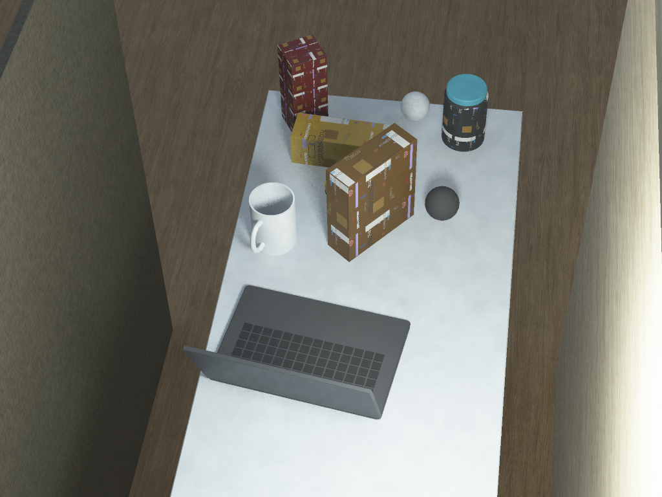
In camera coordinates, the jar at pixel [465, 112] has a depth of 262 cm.
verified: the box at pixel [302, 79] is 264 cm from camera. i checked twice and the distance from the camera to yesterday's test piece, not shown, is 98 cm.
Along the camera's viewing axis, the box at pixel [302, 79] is 264 cm out.
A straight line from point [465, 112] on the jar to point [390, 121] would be 21 cm long.
